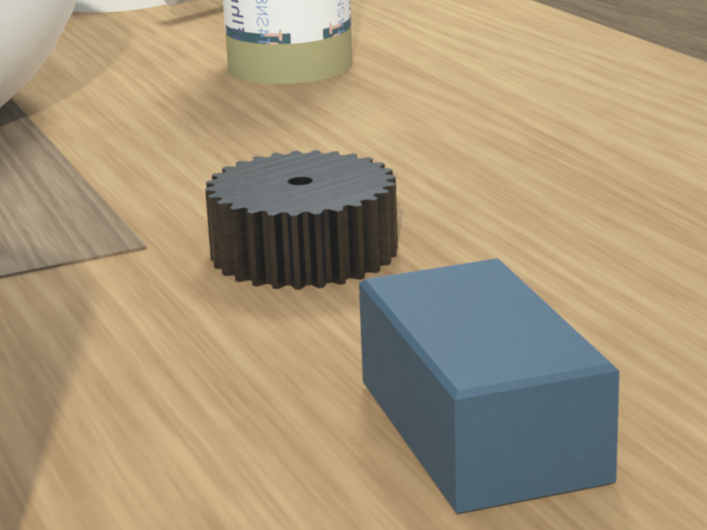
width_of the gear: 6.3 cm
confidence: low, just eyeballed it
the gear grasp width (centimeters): 4.9
